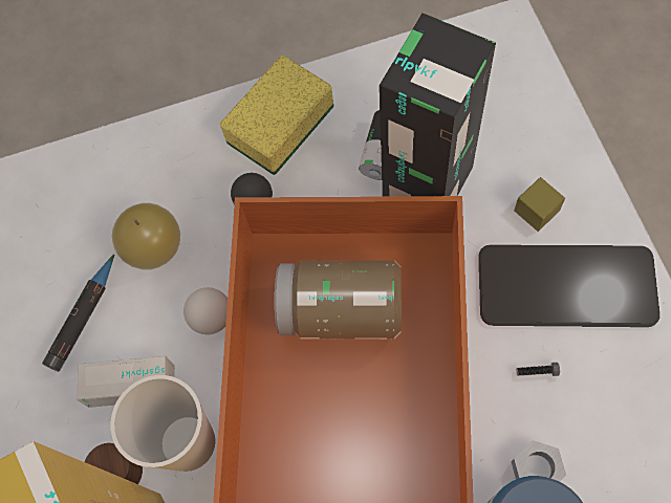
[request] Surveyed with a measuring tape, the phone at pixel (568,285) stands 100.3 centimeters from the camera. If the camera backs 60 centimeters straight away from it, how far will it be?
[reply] 160.3 centimeters
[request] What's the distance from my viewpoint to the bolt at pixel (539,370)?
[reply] ~96.8 centimeters
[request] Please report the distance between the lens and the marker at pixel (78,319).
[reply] ~101.5 centimeters
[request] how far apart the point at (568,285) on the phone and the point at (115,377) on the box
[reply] ~53 centimeters
